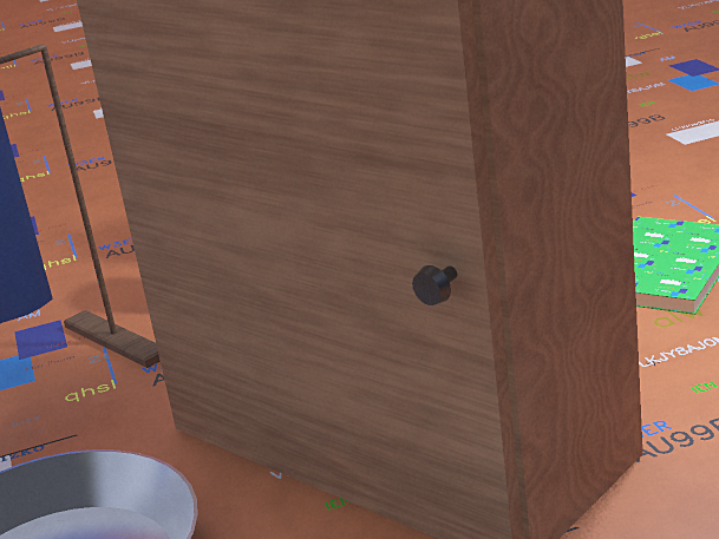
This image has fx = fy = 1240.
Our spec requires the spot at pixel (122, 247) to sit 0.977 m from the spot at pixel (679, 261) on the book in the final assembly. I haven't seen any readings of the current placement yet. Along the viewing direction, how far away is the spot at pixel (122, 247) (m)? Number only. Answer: 1.599
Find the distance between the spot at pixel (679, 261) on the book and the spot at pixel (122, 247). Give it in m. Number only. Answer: 0.703
